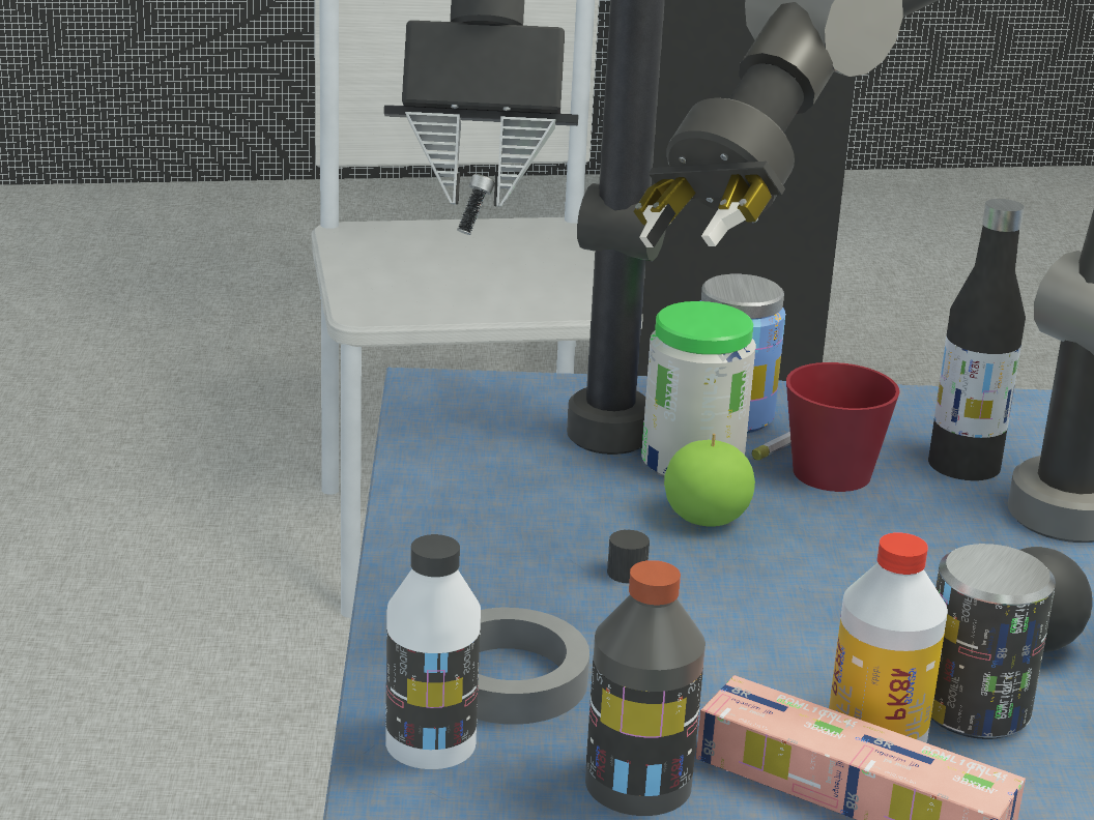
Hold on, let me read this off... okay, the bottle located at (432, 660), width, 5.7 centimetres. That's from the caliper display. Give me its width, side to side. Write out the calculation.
Actual size = 5.7 cm, as given
So the width is 5.7 cm.
